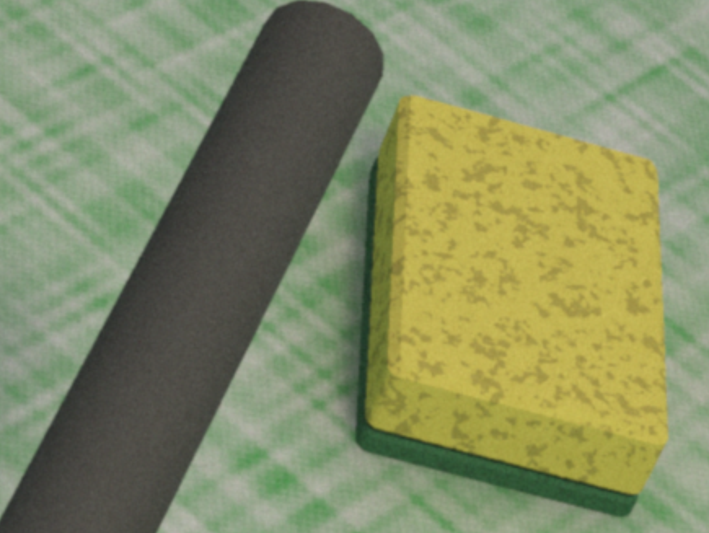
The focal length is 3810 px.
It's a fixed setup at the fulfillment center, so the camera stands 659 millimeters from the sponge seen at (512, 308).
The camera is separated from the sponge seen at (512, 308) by 659 millimeters.
